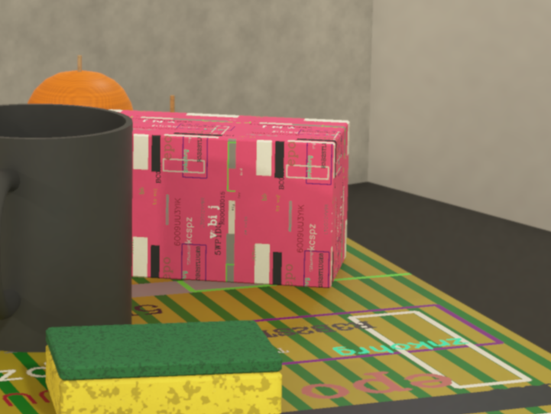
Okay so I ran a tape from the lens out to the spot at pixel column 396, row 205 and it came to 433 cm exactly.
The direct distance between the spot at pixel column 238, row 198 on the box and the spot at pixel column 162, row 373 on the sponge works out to 20 cm.
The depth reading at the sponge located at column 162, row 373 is 76 cm.
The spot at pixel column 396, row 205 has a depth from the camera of 433 cm.
